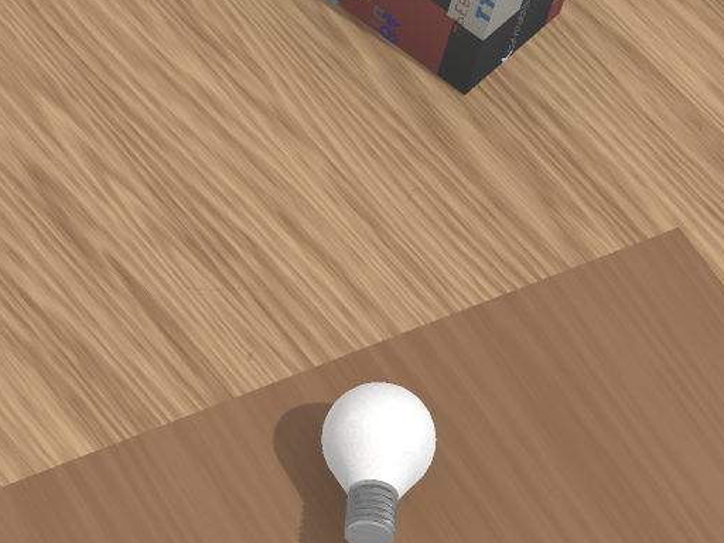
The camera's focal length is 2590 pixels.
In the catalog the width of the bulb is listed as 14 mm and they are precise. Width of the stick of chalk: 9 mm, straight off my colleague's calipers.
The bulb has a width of 14 mm.
